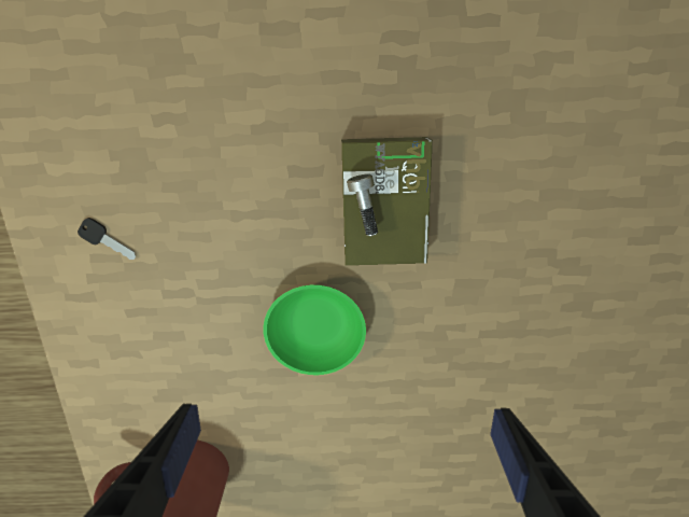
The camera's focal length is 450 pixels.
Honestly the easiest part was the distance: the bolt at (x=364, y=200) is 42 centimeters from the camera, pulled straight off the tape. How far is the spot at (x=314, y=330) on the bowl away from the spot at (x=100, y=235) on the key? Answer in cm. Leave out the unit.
24.9
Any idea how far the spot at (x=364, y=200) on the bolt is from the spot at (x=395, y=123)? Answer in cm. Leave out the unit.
8.7
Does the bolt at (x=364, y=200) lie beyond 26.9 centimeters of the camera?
yes
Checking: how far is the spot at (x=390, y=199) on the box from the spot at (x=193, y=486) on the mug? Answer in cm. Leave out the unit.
39.2
